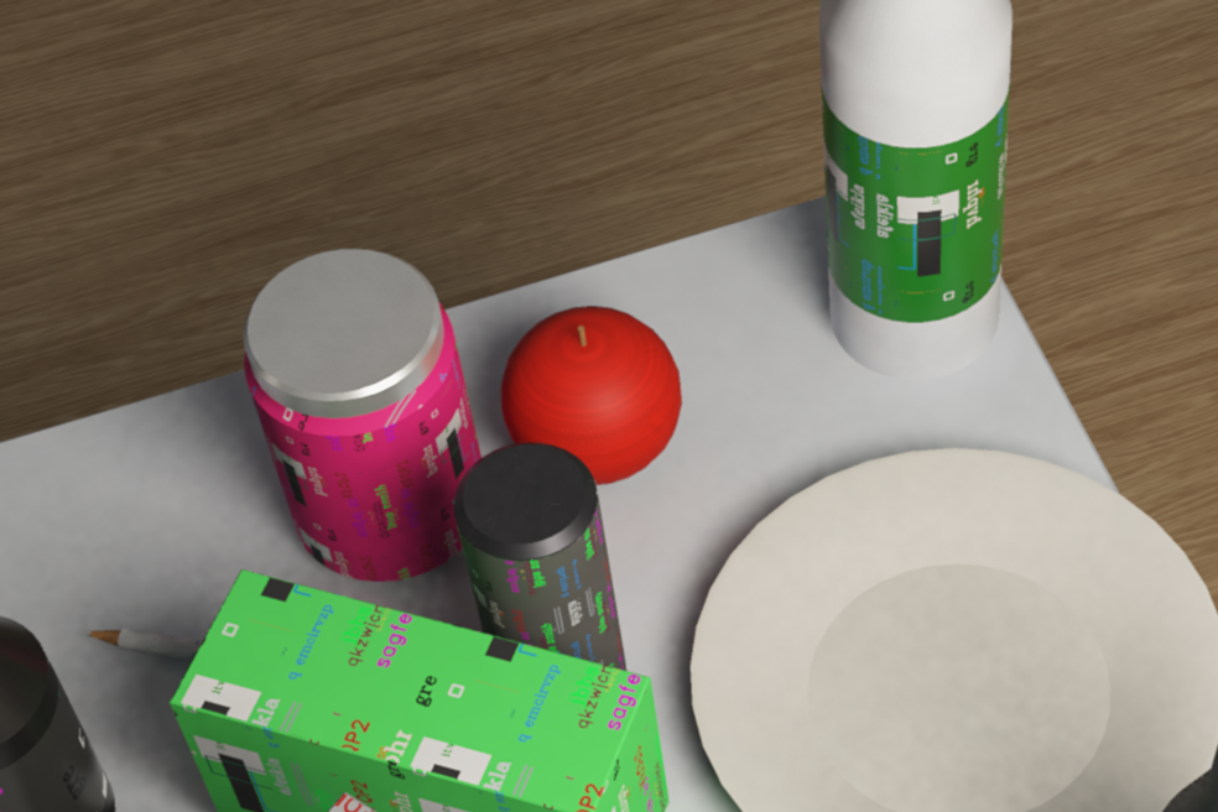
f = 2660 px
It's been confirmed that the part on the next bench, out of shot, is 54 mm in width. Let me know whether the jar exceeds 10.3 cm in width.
No.
